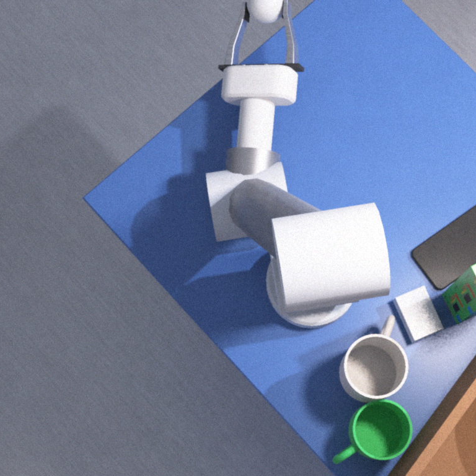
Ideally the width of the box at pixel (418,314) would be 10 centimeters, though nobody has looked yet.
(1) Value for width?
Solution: 5 centimeters.
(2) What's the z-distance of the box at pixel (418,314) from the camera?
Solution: 133 centimeters.
